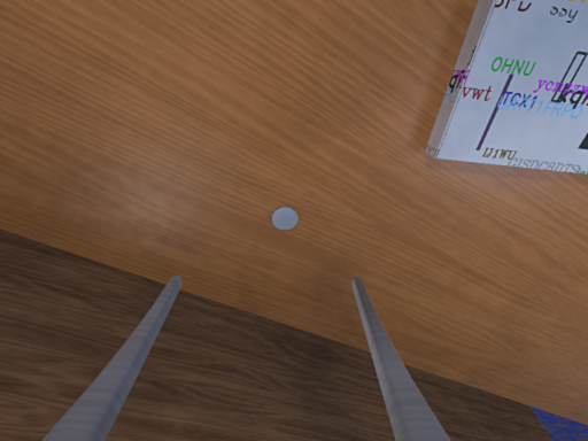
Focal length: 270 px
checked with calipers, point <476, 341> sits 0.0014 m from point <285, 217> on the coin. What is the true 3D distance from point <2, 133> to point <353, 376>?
0.574 m.
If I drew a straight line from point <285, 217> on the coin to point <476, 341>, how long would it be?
That 0.0014 m doesn't fit this picture. I'd estimate 0.274 m.
